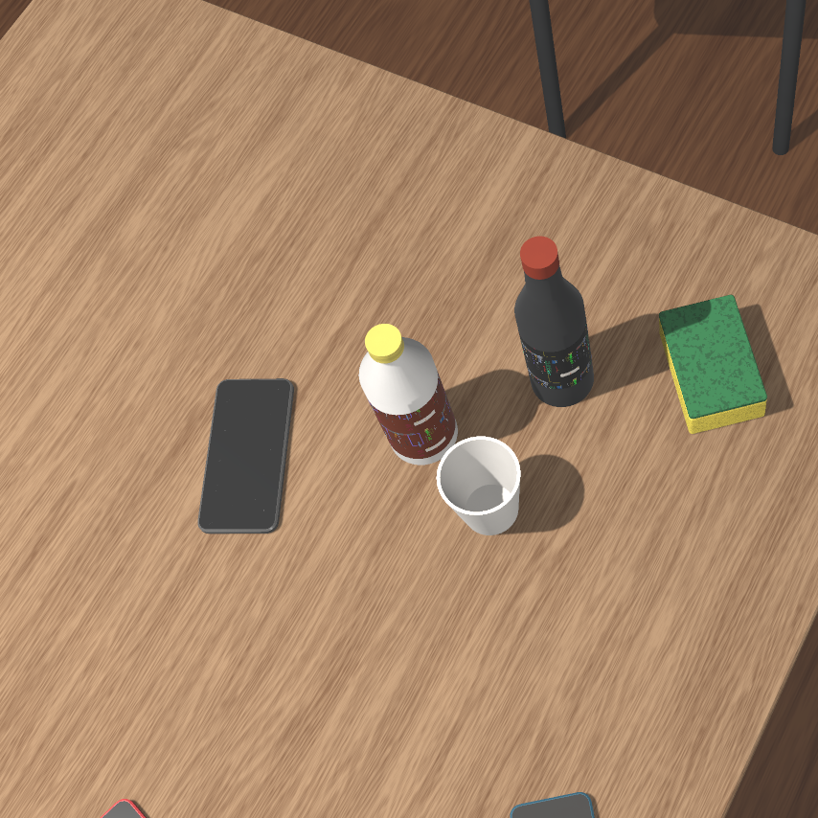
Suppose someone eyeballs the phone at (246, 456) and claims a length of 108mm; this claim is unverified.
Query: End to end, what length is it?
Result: Approx. 152mm
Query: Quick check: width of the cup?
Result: Approx. 81mm
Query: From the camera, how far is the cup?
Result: Approx. 1260mm
